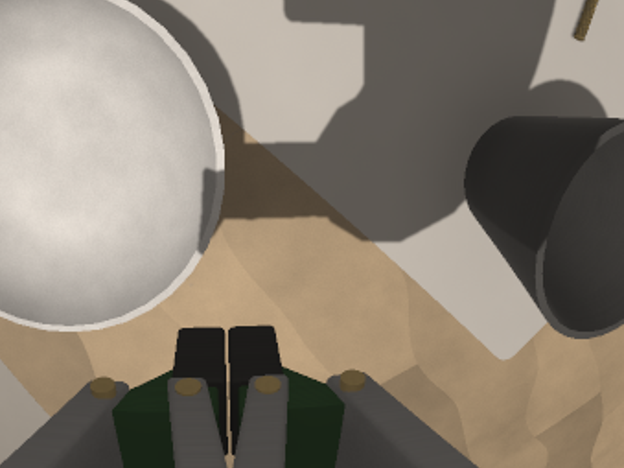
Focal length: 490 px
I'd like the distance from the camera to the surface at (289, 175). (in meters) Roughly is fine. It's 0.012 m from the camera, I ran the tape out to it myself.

I think there's been a mix-up: it looks like 0.21 m, not 0.012 m.

